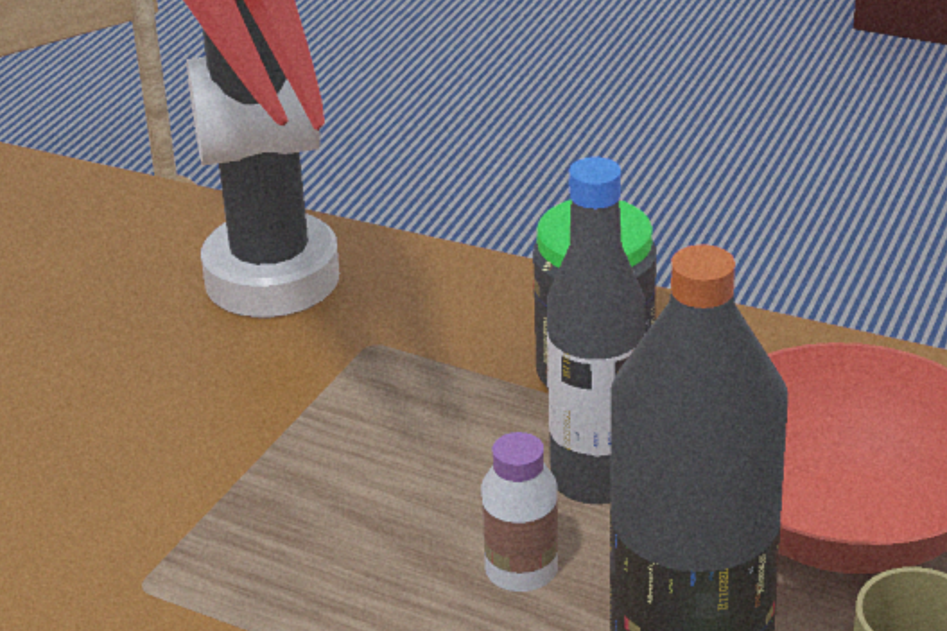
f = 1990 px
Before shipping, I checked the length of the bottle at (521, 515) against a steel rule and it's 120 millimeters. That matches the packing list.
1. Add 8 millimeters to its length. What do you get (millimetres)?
128 millimeters.
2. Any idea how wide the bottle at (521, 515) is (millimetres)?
52 millimeters.
